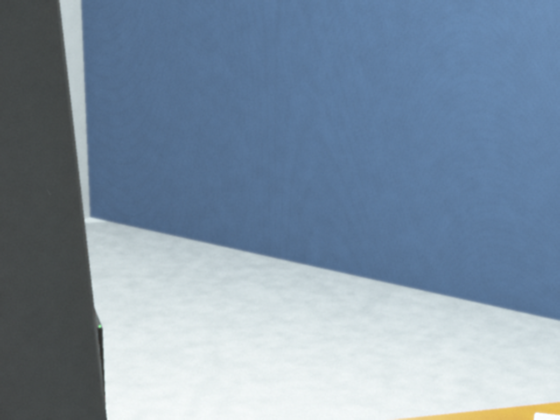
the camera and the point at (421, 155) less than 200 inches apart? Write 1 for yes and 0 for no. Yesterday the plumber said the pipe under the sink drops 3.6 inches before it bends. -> 1
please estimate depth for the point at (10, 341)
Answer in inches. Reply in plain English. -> Estimated at 17.3 inches.
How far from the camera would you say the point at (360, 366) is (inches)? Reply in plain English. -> It's about 138.8 inches away.
